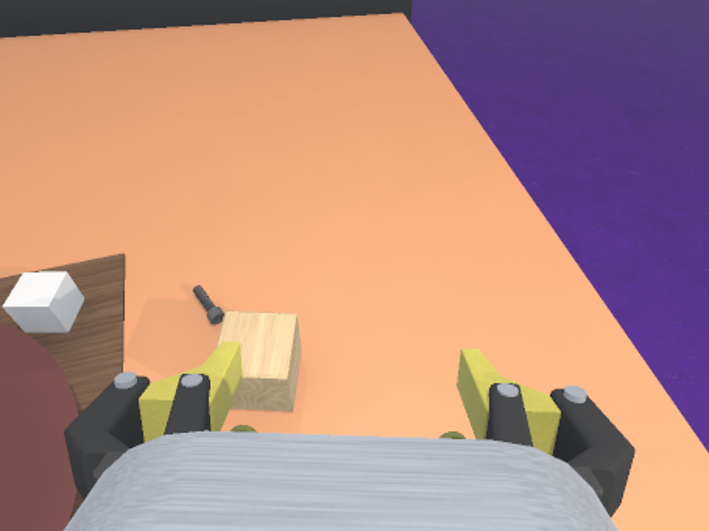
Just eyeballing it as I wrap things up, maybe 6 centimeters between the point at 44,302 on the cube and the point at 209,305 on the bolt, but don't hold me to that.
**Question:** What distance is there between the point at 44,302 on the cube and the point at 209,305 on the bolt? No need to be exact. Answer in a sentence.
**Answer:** In the real scene, the point at 44,302 on the cube and the point at 209,305 on the bolt are separated by 9 centimeters, point to point.

